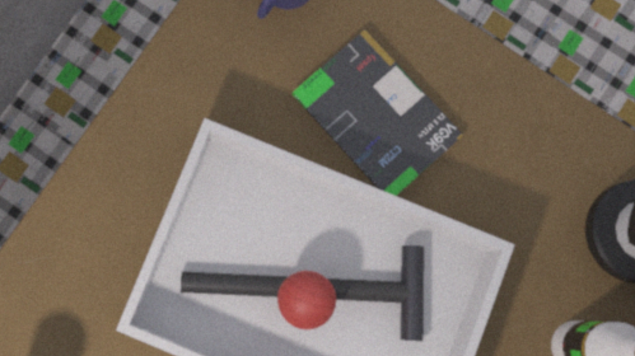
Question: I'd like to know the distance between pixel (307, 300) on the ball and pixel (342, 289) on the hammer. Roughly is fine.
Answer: Roughly 8cm

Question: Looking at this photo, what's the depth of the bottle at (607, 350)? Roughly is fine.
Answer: Roughly 119cm

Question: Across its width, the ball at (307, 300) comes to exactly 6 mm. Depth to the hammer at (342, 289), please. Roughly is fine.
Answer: Roughly 133cm

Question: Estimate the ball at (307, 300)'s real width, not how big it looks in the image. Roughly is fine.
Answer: I think there's been a mix-up: it looks like 6cm, not 6 mm.

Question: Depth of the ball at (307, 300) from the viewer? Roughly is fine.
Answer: Roughly 126cm

